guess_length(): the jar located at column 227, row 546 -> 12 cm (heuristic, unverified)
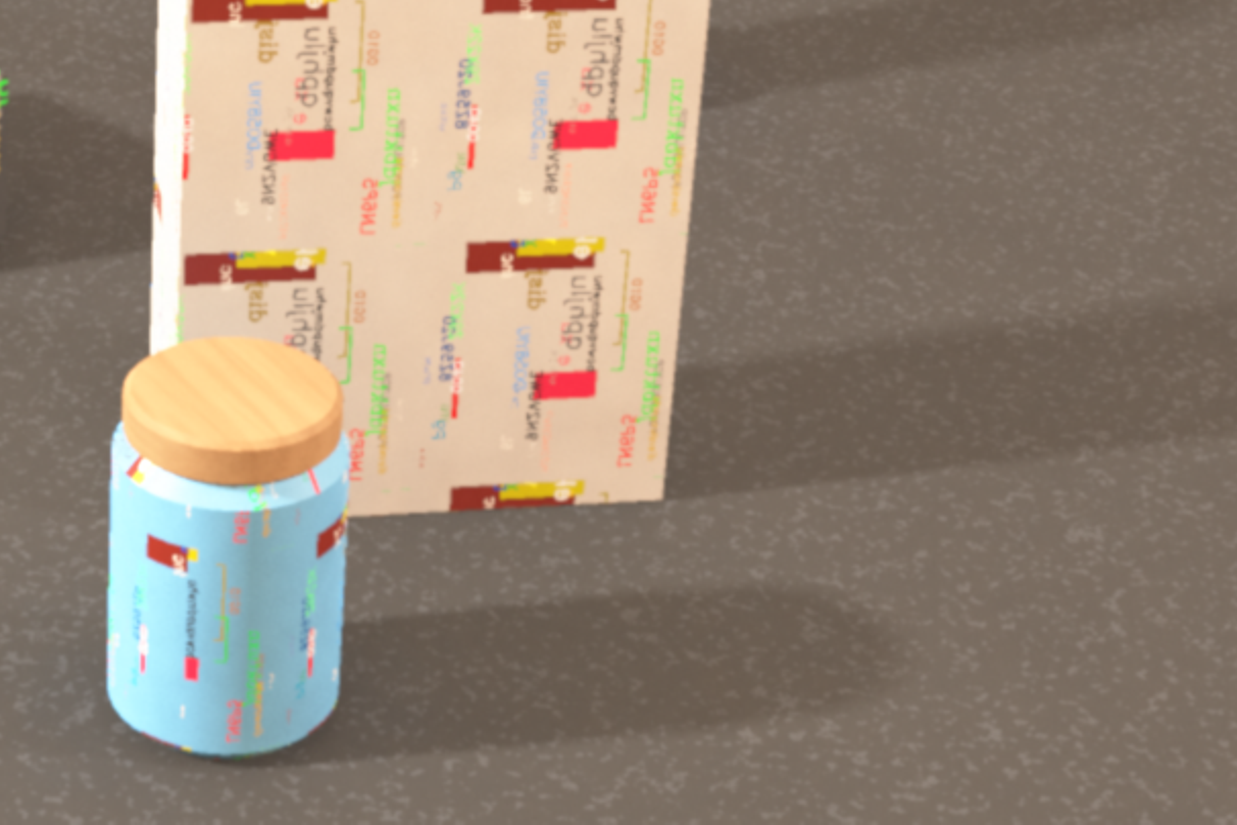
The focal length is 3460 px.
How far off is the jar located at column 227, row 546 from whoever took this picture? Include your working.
True span ≈ 12.3 cm
Edge pixels: (222, 758), (235, 338)
Span in pixels = √((235 − 222)² + (758 − 338)²) = 420 px
Depth = focal length × true span / span in pixels = 3460 × 12.3 / 420 = 101.3 cm
